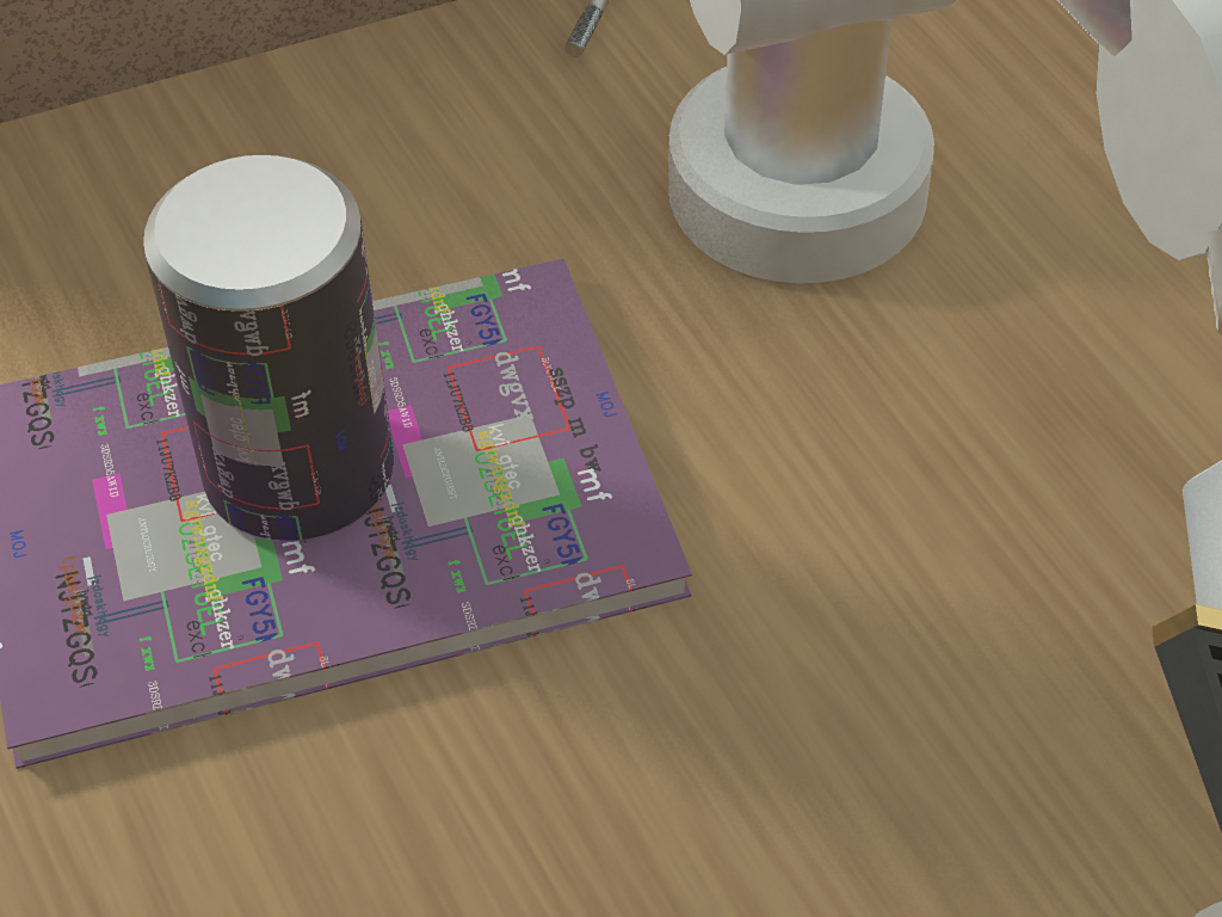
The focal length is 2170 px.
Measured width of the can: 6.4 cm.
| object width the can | 6.4 cm. |
